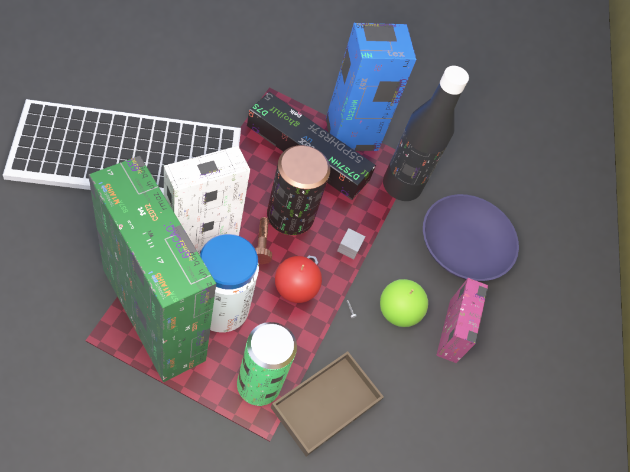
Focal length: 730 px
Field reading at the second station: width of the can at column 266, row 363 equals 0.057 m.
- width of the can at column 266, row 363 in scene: 0.057 m
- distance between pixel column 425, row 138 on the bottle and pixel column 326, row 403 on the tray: 0.406 m
